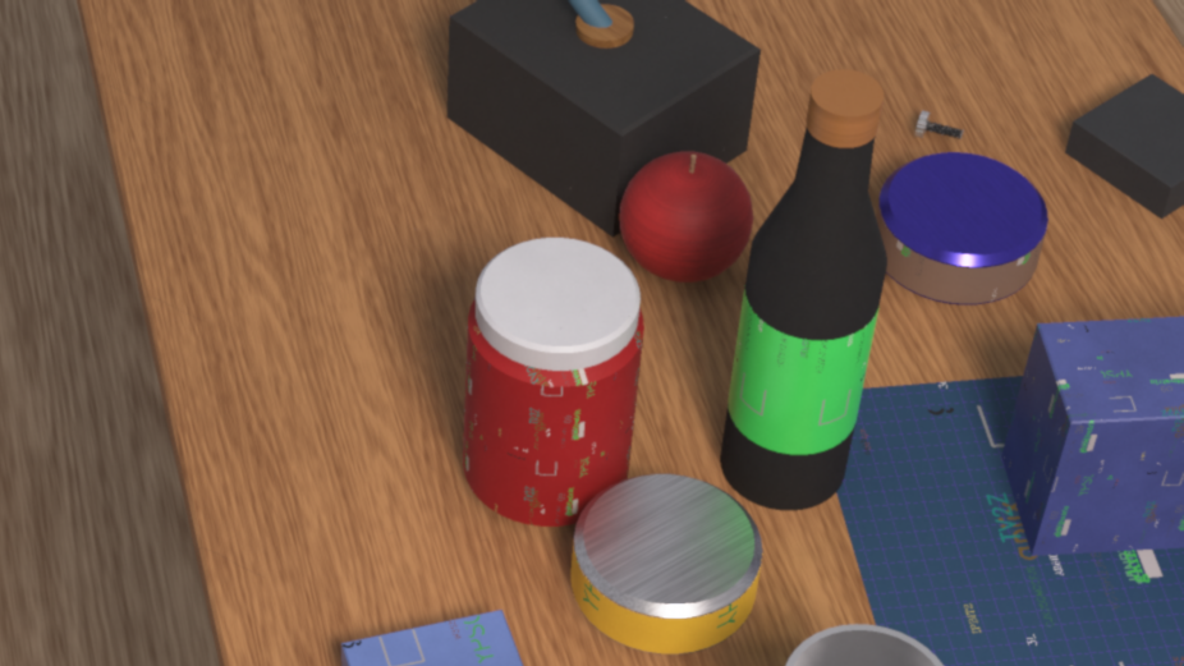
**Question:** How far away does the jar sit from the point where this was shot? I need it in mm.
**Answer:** 1139 millimetres.

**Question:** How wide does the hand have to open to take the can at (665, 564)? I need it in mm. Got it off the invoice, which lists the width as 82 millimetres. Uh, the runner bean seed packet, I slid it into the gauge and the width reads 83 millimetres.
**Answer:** 82 millimetres.

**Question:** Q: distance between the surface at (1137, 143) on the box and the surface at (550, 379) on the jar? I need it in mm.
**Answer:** 412 millimetres.

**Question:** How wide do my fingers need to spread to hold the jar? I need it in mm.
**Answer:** 76 millimetres.

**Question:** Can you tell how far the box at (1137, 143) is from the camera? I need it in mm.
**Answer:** 1352 millimetres.

